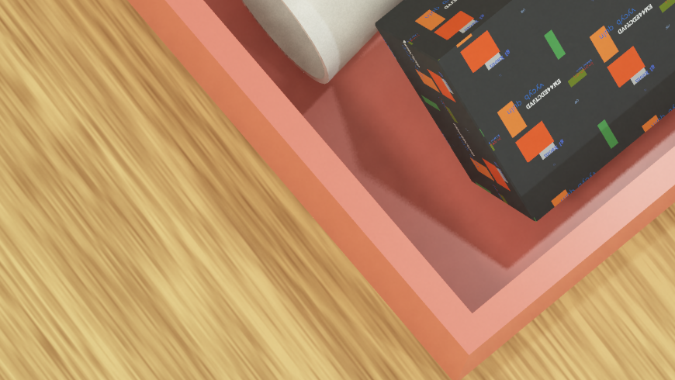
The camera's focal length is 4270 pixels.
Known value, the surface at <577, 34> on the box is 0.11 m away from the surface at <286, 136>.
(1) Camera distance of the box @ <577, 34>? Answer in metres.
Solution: About 1.52 m.
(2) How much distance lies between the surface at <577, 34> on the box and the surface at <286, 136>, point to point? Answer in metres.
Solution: 0.11 m.
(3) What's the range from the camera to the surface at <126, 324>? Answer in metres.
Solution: About 1.56 m.
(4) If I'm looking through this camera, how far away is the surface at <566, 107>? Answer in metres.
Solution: About 1.53 m.
